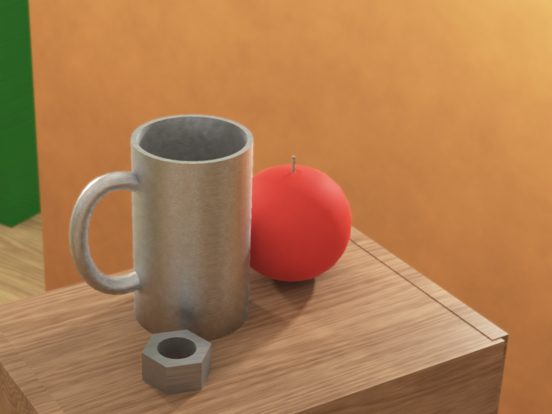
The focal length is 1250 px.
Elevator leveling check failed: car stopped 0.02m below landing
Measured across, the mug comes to 0.1m.
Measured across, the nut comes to 0.04m.
